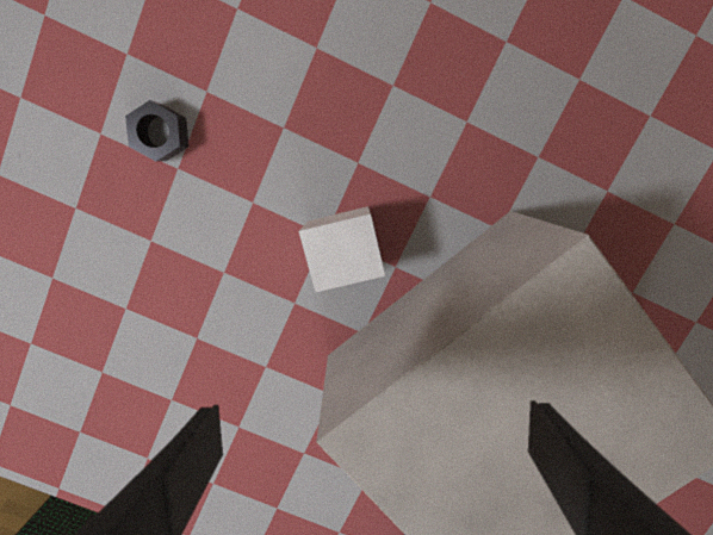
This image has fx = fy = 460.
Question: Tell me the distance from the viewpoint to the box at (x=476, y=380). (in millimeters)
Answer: About 180 mm

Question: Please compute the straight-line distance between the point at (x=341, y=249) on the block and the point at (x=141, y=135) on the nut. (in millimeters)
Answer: About 120 mm

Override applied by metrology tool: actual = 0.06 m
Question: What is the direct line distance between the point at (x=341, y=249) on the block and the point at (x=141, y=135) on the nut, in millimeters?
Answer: 60 mm

